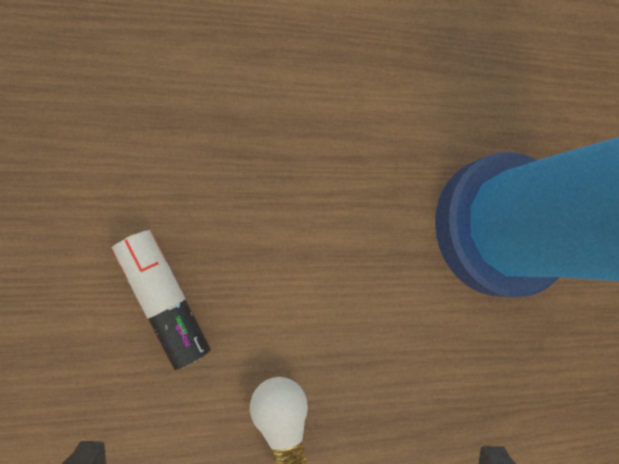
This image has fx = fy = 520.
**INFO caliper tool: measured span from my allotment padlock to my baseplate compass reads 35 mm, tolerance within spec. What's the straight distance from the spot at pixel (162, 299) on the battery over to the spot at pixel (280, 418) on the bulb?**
83 mm

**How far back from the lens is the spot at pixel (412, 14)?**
333 mm

